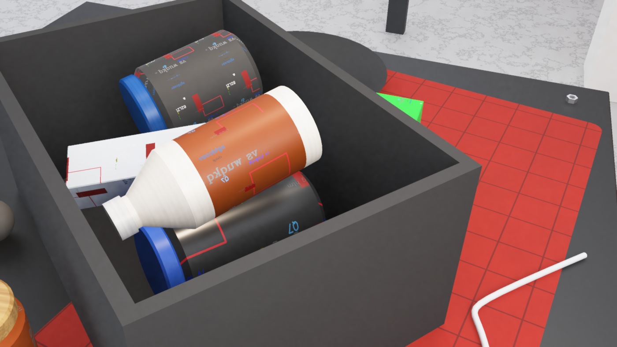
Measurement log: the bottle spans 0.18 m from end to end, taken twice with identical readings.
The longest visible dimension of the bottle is 0.18 m.
